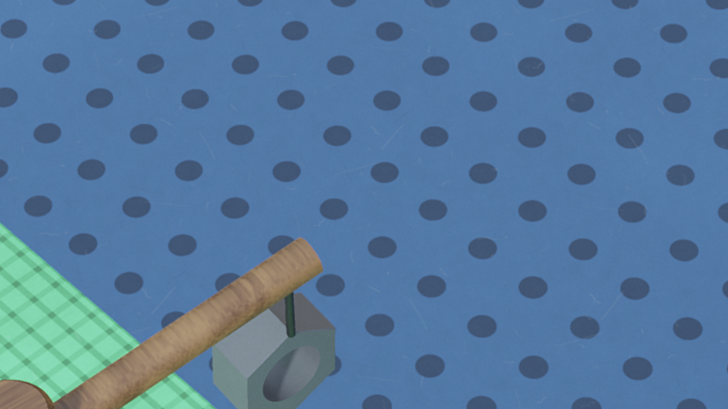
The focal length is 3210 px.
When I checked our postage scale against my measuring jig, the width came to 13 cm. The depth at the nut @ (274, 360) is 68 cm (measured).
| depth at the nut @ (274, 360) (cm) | 68 |
